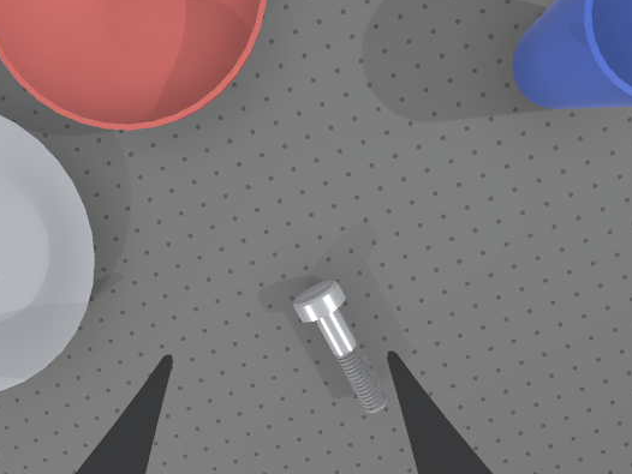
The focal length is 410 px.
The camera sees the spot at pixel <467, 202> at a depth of 0.262 metres.
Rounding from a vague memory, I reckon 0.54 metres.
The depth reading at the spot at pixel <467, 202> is 0.262 metres.
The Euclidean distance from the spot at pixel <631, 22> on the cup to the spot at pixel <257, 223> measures 0.235 metres.
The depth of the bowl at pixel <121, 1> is 0.23 metres.
